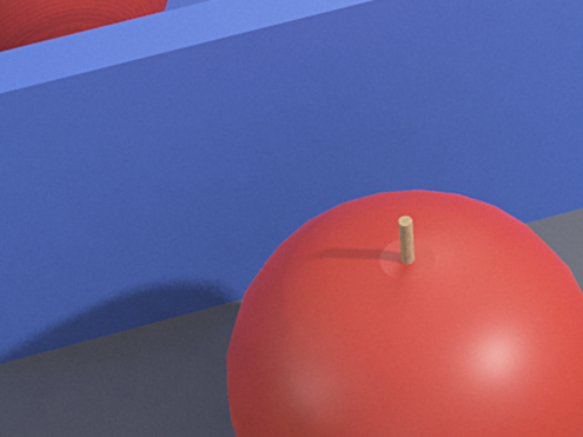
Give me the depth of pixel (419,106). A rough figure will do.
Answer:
59 cm
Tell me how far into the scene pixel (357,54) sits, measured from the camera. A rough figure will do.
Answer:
58 cm
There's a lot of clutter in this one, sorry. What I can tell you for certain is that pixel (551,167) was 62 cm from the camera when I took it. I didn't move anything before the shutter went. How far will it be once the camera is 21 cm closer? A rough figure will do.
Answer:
41 cm
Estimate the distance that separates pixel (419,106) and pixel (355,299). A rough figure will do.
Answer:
8 cm
